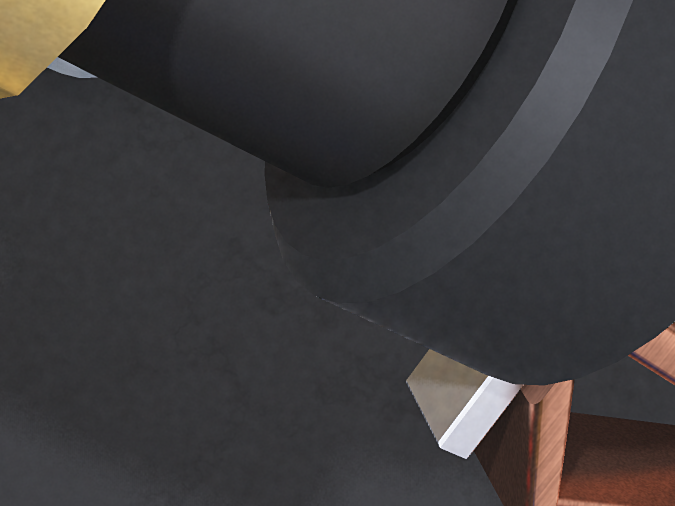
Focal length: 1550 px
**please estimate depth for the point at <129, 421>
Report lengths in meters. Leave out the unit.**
0.484

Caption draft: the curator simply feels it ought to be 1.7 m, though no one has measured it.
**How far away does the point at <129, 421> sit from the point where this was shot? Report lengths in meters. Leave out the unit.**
0.484

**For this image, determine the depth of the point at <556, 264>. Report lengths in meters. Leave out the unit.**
0.179

